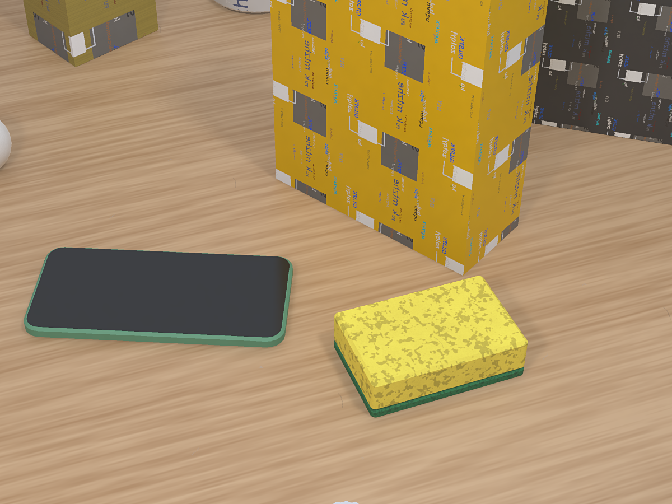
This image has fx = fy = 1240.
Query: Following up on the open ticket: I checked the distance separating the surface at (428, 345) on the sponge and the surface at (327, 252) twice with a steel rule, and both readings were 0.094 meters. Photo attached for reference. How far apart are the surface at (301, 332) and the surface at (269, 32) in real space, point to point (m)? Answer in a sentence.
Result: The surface at (301, 332) and the surface at (269, 32) are 0.252 meters apart.
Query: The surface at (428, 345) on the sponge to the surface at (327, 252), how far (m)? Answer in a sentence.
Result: The distance from the surface at (428, 345) on the sponge to the surface at (327, 252) is 0.094 meters.
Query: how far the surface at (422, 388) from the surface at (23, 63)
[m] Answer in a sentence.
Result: In the real scene, the surface at (422, 388) and the surface at (23, 63) are separated by 0.336 meters, point to point.
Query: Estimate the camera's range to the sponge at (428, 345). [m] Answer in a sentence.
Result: The depth of the sponge at (428, 345) is 0.514 meters.
